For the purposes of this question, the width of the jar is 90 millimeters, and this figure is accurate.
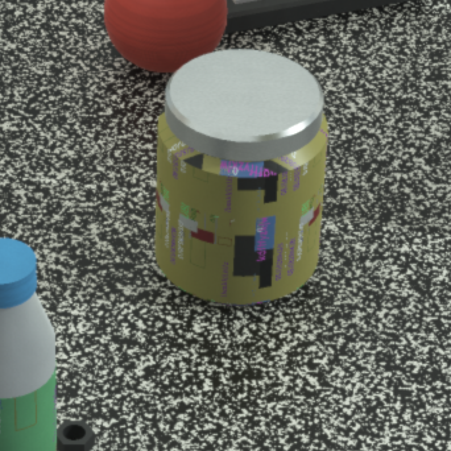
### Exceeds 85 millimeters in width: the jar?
Yes

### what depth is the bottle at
1152 millimeters

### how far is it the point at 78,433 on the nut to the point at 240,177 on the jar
160 millimeters

